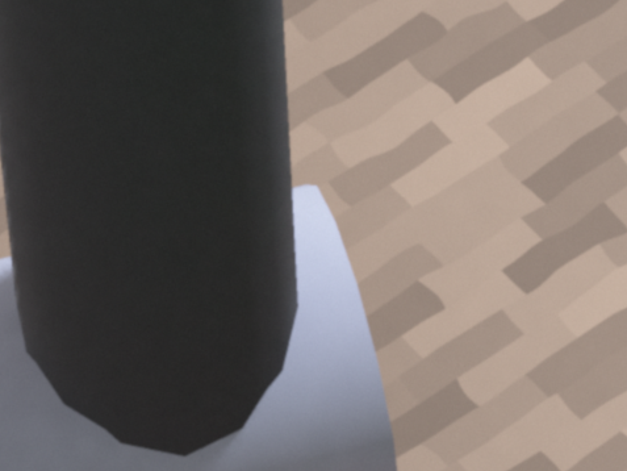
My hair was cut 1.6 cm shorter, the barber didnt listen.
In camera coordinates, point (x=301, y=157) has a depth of 247 cm.
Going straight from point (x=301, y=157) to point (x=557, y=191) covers 9 cm.
